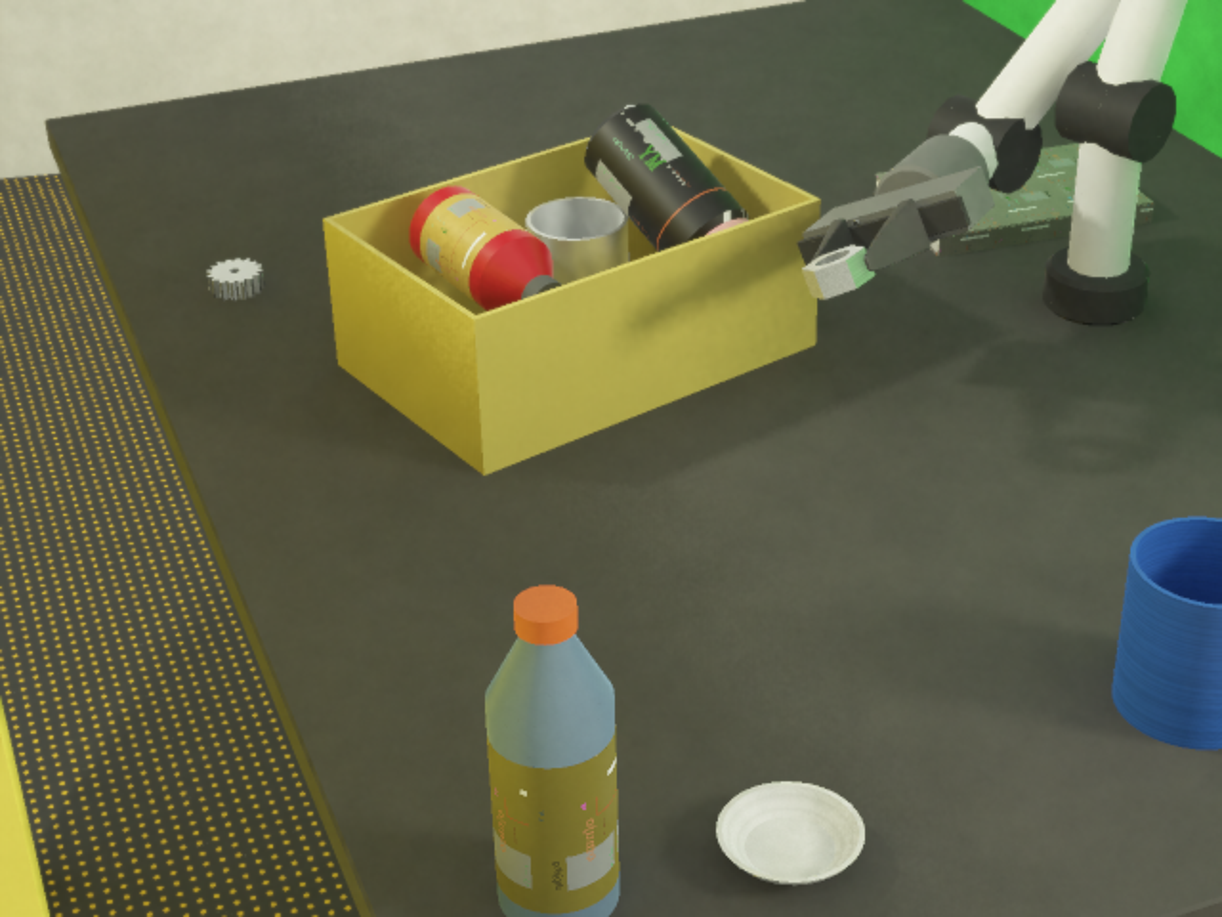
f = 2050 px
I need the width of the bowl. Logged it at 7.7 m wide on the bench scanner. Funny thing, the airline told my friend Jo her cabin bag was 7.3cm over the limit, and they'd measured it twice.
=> It looks closer to 7.7cm, so I'd double-check that 7.7 m.
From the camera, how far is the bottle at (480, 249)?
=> 143.3cm.
